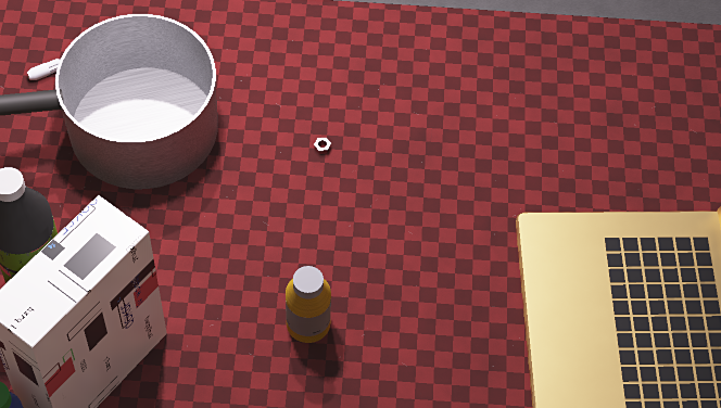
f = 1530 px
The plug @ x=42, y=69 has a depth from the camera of 1.73m.
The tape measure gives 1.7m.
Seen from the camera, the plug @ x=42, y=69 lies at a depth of 1.7m.
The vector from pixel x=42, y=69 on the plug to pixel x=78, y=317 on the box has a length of 0.44m.
